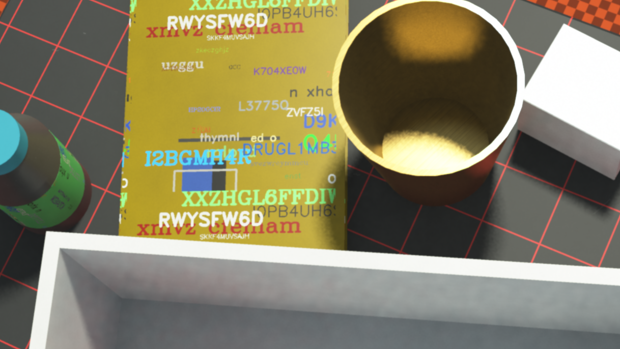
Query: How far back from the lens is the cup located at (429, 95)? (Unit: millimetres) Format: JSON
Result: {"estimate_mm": 779}
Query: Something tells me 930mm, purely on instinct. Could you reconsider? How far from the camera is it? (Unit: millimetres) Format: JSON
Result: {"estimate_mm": 779}
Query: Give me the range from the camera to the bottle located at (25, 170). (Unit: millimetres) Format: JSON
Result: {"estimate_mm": 713}
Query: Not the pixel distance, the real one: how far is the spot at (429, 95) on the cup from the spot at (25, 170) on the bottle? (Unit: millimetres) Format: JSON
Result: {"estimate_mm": 218}
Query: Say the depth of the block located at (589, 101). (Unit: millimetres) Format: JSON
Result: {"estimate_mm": 720}
